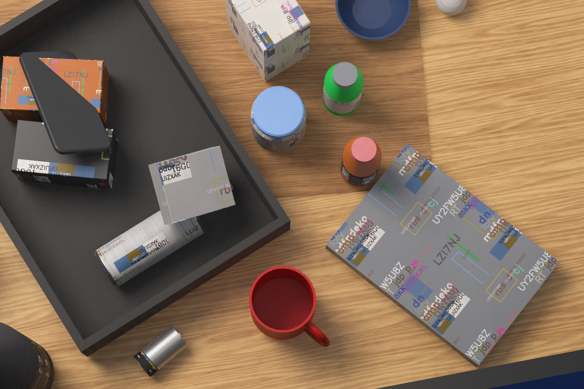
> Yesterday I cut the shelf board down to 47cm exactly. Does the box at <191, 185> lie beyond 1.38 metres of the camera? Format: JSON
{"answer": true}
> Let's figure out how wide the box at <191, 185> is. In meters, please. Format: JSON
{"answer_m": 0.09}
